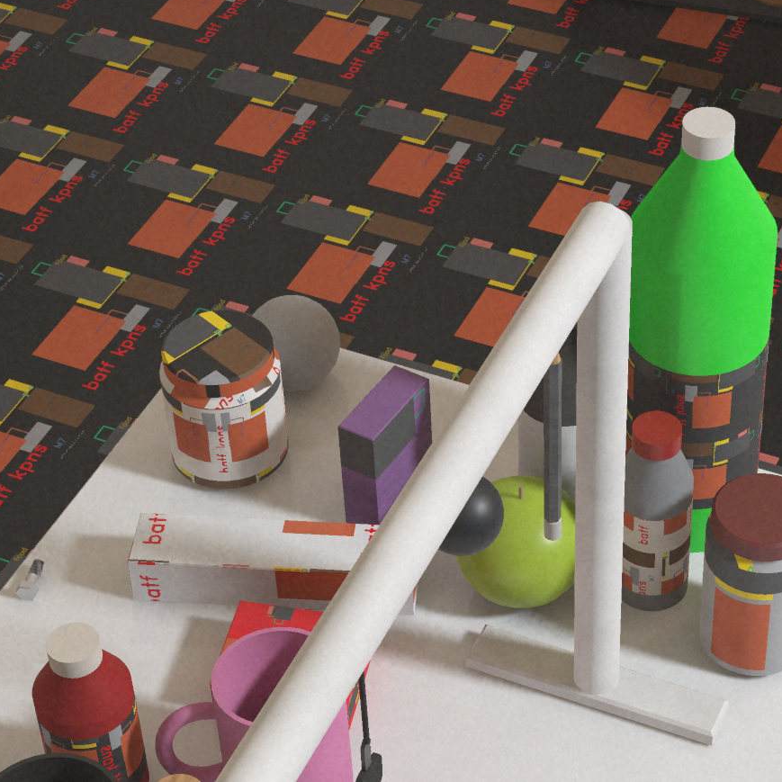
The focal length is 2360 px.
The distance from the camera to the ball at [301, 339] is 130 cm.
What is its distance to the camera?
130 cm
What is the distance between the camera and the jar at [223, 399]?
~123 cm
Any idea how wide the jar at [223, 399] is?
~6 cm
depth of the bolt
~122 cm
